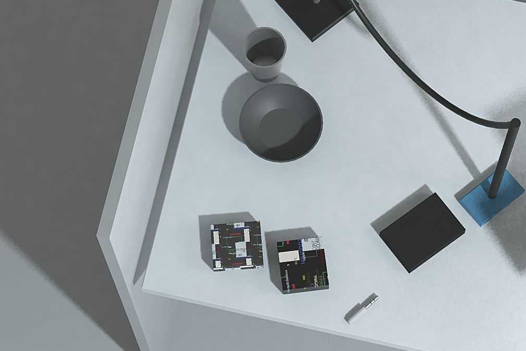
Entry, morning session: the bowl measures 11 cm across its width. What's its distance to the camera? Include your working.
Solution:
Real size = 11.0 cm, as given
Opposite edges: (239, 122), (322, 122)
Size in the image = 322 - 239 = 83 px
Focal length ≈ 1820 px
Distance = focal length × real size / size in the image = 1820 × 11.0 / 83 = 241.2 cm
